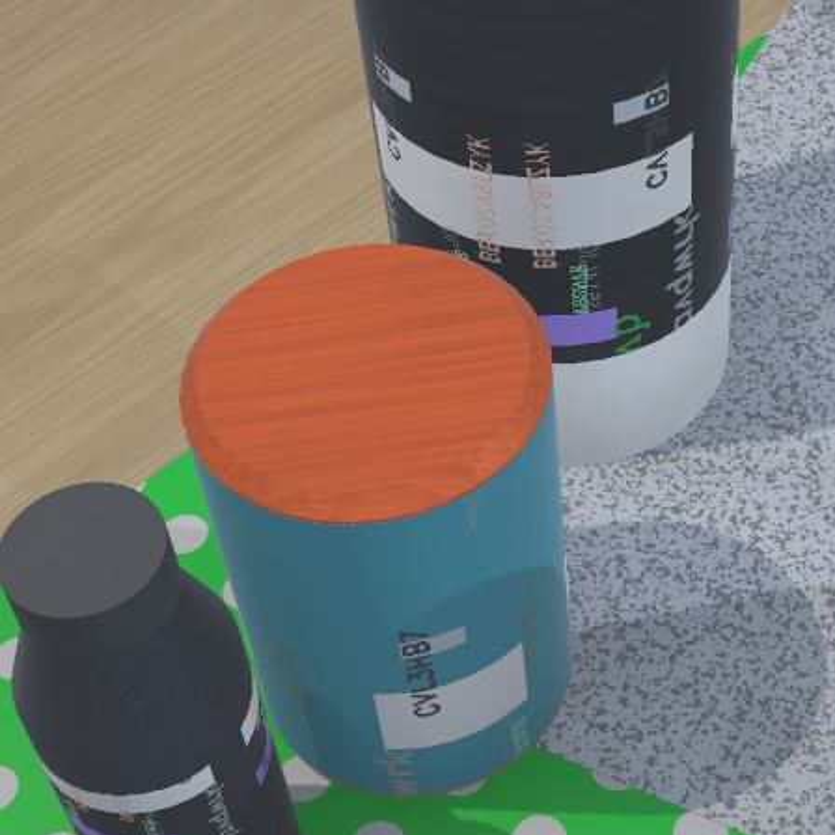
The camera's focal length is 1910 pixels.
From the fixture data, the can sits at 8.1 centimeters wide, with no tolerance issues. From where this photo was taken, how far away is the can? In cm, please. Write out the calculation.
Actual span ≈ 8.1 cm (from the question)
Endpoints: (215, 533), (562, 508)
Apparent span = √((562 − 215)² + (533 − 508)²) = 348 px
Depth = focal length × actual span ÷ apparent span = 1910 × 8.1 ÷ 348 = 44.5 cm
